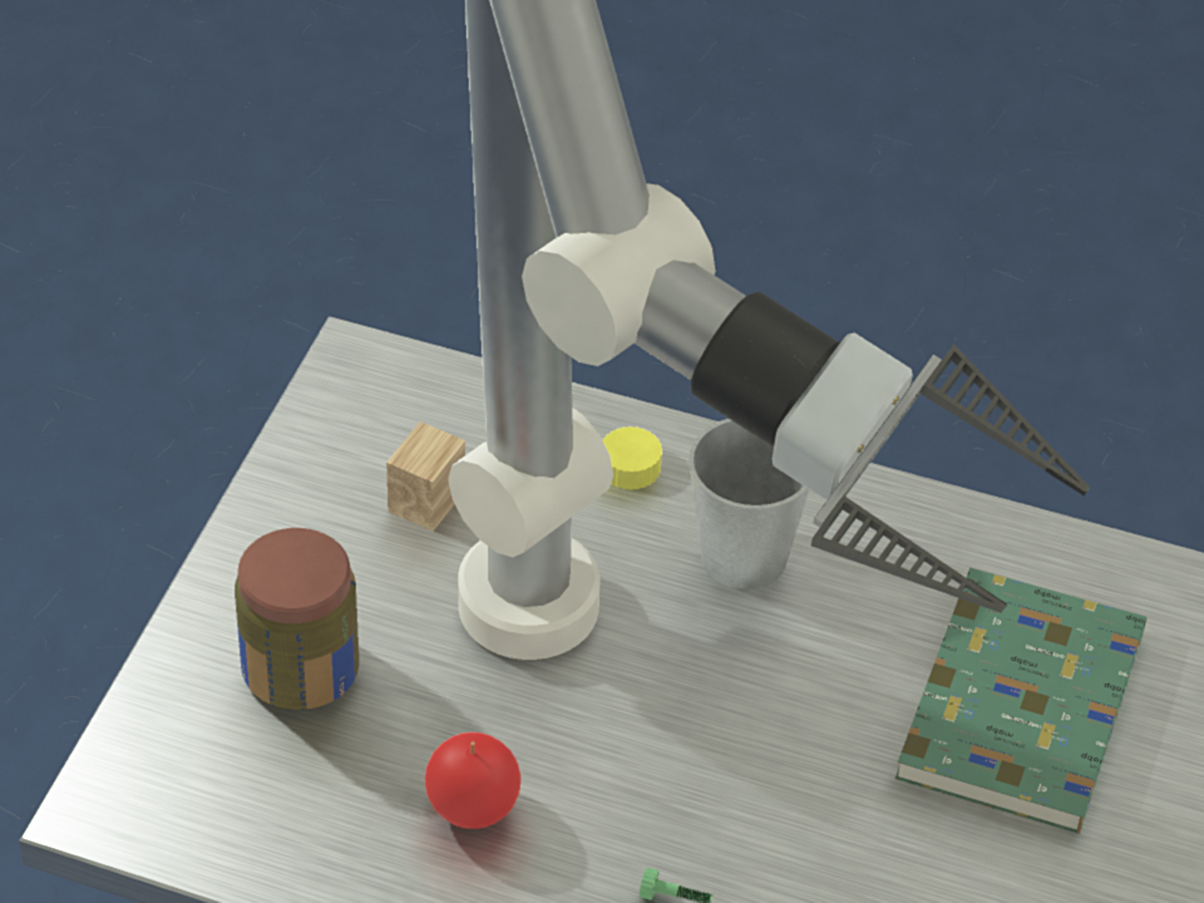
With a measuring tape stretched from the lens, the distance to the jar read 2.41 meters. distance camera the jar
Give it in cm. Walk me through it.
Depth = 241.0 cm, as given
There's nothing to calculate: the depth is 241.0 cm.
